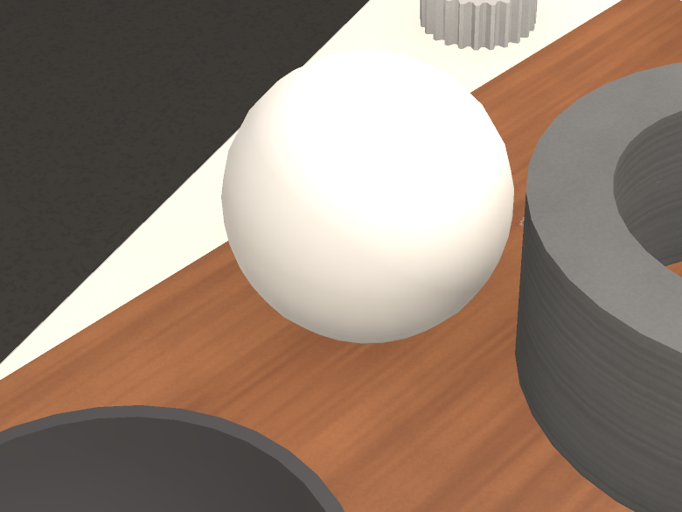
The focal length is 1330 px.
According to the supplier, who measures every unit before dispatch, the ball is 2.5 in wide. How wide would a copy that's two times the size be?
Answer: 5 in
